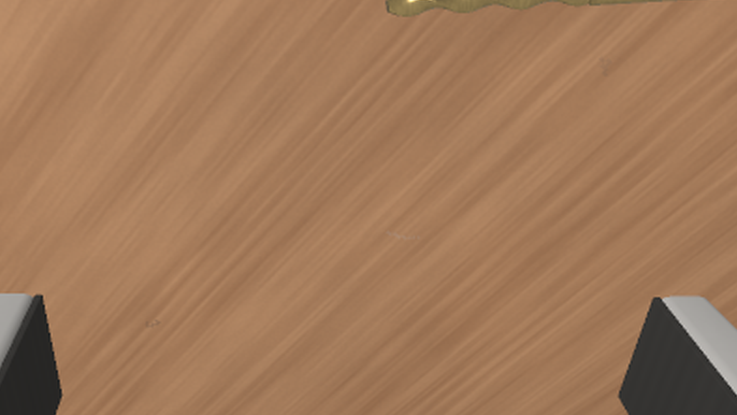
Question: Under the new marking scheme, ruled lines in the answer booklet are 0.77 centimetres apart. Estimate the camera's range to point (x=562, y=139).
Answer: 14.5 centimetres.

